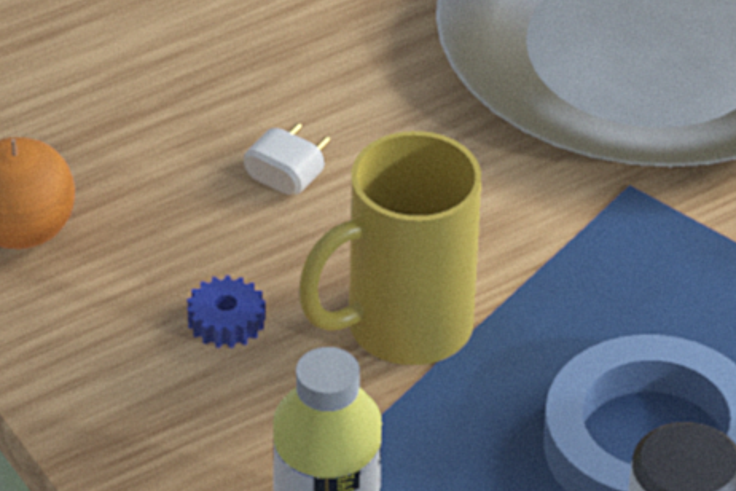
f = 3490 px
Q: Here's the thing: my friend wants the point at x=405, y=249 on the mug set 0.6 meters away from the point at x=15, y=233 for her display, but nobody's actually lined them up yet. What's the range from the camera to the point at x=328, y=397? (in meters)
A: about 1.7 meters
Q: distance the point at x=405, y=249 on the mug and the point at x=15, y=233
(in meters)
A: about 0.2 meters
